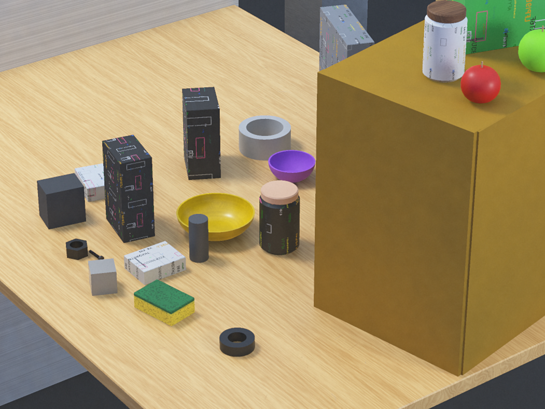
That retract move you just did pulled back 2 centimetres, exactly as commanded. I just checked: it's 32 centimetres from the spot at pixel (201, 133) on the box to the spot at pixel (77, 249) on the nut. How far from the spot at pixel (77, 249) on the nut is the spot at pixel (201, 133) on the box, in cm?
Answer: 32 centimetres
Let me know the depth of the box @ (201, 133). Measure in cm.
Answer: 290 centimetres
